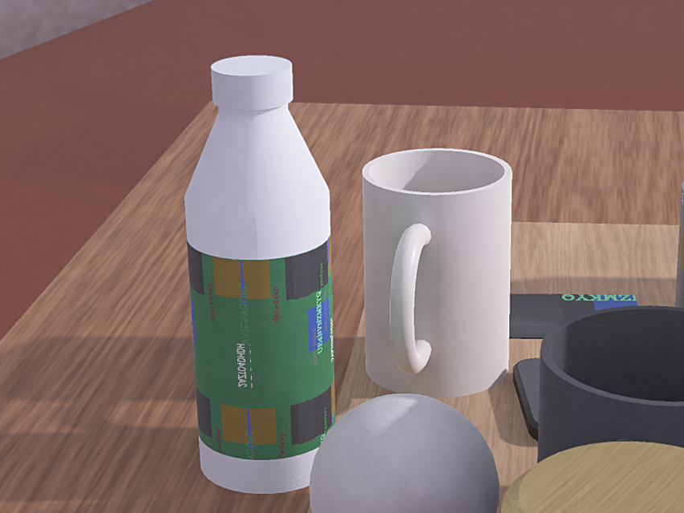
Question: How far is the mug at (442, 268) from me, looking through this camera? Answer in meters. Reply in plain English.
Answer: That's 0.684 m.

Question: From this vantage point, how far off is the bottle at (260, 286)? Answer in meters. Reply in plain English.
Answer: Roughly 0.598 m.

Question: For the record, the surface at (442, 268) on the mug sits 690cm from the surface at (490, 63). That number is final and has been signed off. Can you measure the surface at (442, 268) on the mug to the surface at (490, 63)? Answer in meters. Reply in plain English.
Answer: 6.9 m, as you mentioned.

